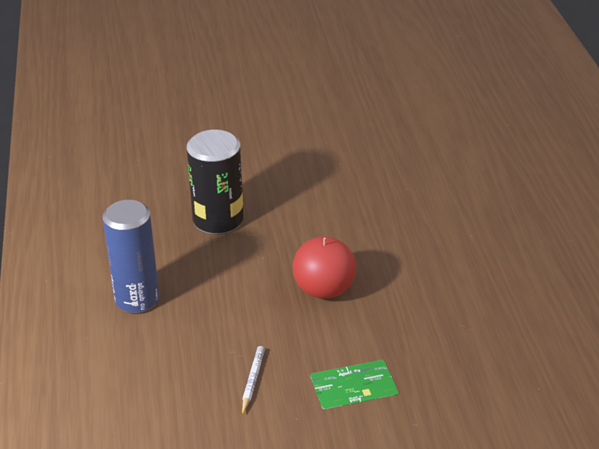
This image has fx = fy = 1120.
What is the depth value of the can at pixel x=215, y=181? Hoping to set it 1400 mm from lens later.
Approximately 1377 mm
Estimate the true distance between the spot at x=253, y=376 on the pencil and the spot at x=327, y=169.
Approximately 408 mm
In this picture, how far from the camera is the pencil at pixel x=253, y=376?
Approximately 1226 mm
